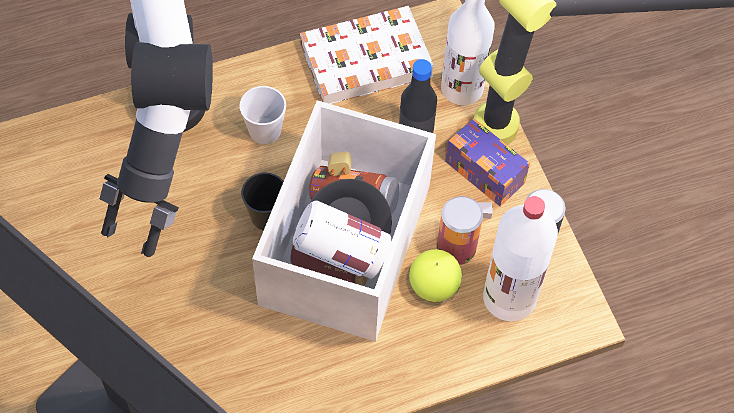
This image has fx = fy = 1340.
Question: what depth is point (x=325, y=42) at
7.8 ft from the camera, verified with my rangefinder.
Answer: 7.8 ft

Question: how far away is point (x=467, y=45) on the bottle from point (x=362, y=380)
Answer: Around 1.9 ft

